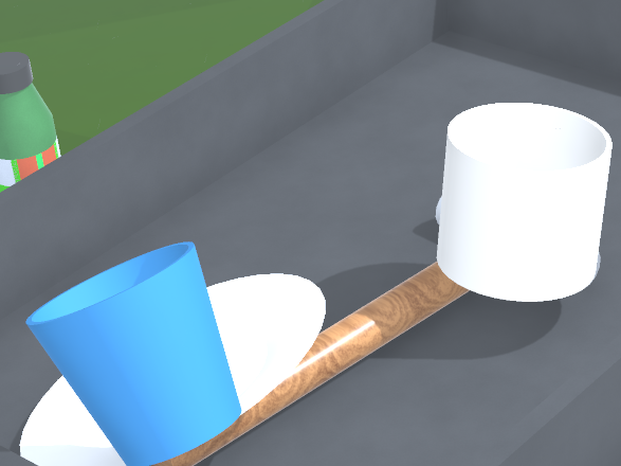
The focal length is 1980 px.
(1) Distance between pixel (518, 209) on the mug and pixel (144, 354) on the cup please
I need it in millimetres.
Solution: About 239 mm
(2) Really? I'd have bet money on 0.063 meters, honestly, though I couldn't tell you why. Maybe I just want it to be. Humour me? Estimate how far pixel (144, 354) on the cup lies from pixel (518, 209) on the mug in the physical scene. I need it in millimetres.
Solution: About 239 mm
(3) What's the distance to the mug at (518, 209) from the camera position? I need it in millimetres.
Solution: About 1062 mm
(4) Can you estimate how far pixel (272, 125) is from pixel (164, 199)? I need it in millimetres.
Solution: About 105 mm
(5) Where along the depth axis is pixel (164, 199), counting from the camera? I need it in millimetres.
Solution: About 1276 mm
